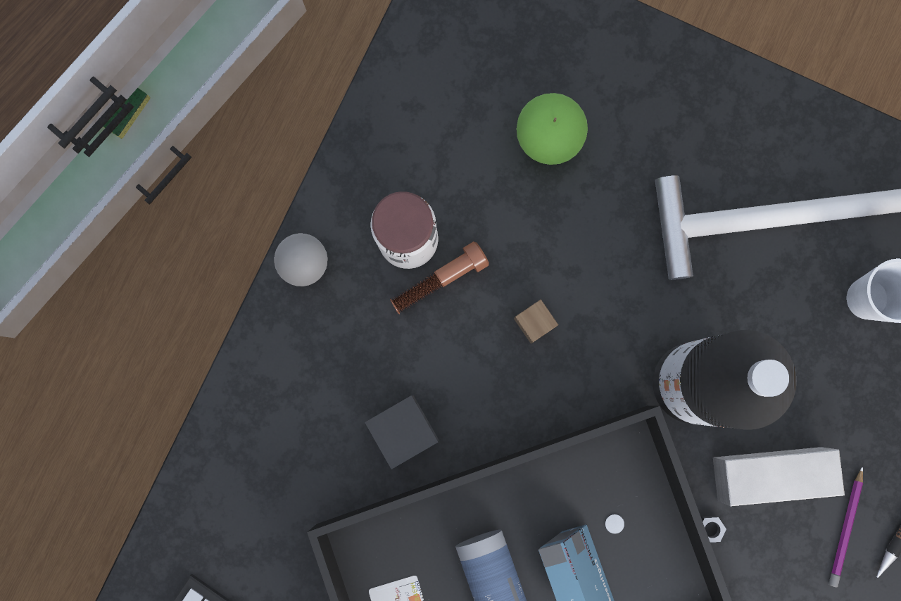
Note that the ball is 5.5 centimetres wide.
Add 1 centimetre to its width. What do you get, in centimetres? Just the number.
6.5
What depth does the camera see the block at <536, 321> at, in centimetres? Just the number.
122.2
